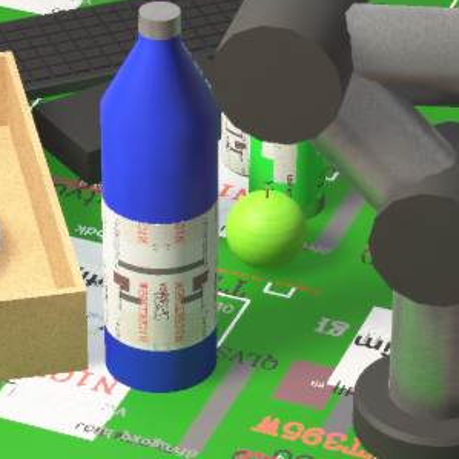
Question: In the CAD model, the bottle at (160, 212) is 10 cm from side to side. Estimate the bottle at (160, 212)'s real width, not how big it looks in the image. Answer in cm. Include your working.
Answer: Physical size = 10.0 cm (as stated)
Answer: 10.0 cm
